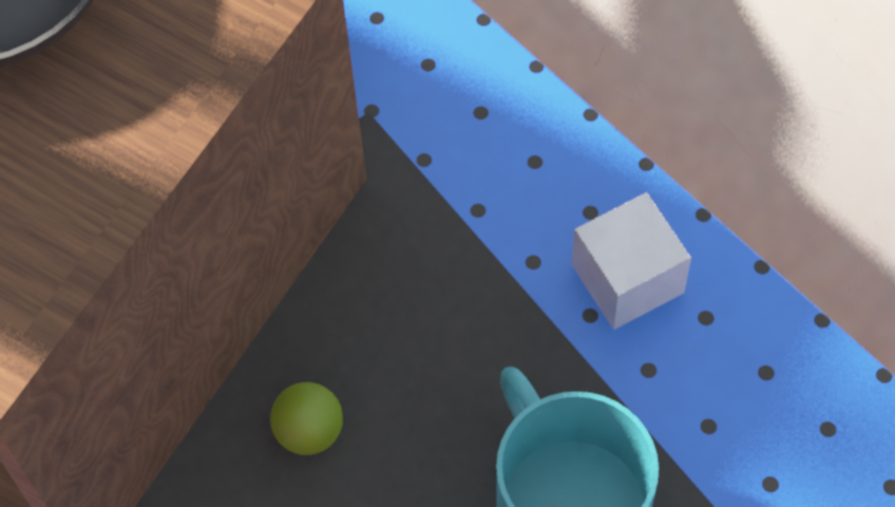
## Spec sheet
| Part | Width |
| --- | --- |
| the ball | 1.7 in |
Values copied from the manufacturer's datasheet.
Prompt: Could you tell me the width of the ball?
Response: 1.7 in

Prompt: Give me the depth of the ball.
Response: approximately 46.5 in

